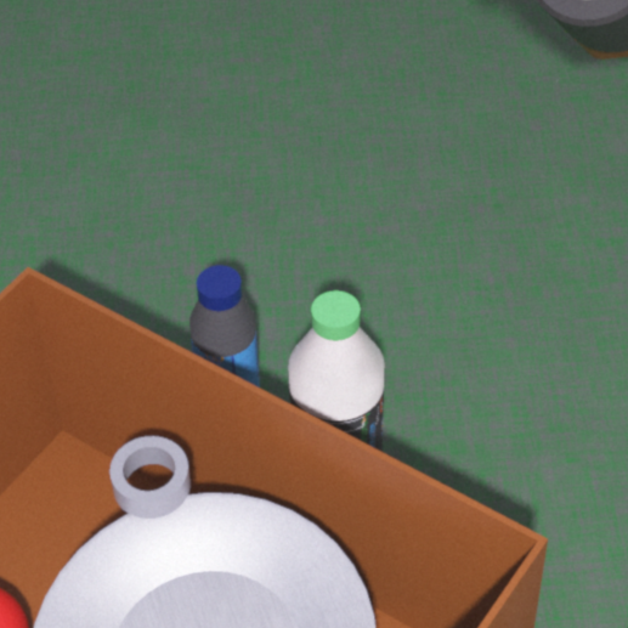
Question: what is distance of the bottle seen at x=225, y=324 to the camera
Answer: 1.134 meters

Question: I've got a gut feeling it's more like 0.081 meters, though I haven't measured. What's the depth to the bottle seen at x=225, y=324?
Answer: 1.134 meters

